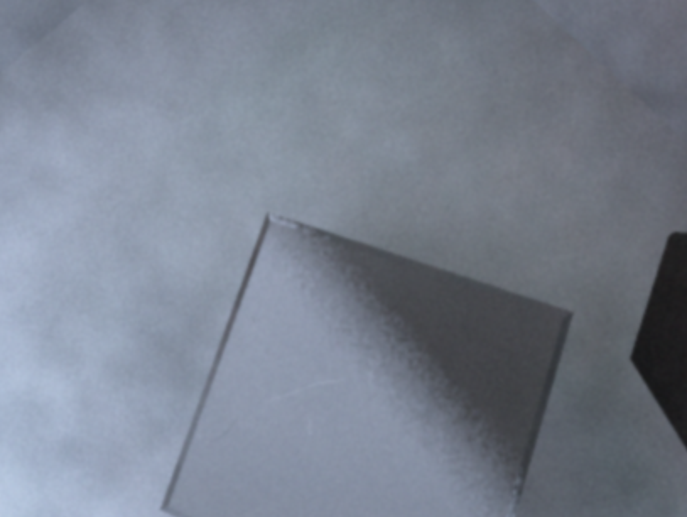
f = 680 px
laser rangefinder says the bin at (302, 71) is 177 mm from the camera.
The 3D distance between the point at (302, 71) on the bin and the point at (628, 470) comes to 122 mm.
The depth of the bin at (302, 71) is 177 mm.
